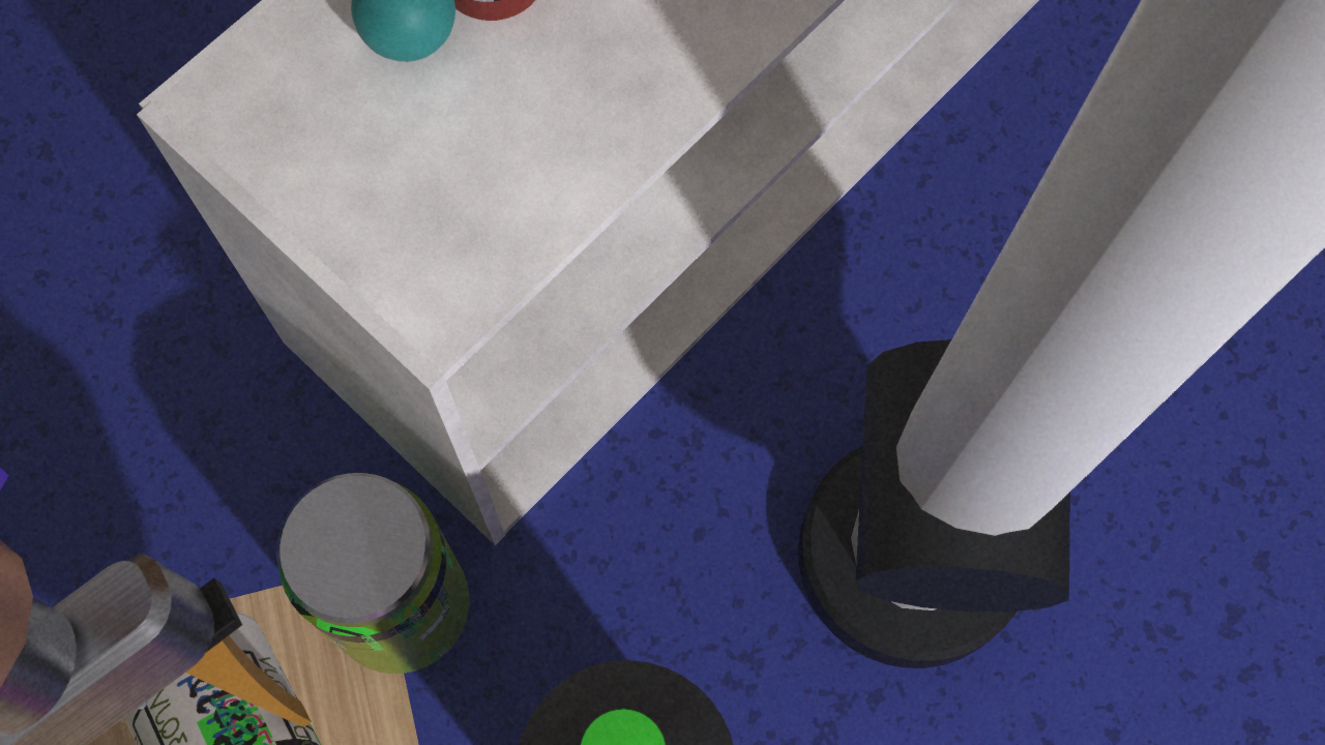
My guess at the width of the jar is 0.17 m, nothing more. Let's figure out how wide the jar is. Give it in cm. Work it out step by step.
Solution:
Depth ≈ 74.1 cm
Opposite edges: (318, 629), (432, 516)
Size in the image = sqrt((432 - 318)^2 + (629 - 516)^2) = 161 px
Focal length ≈ 1580 px
Actual size = depth * size in the image / focal length = 74.1 * 161 / 1580 = 7.6 cm
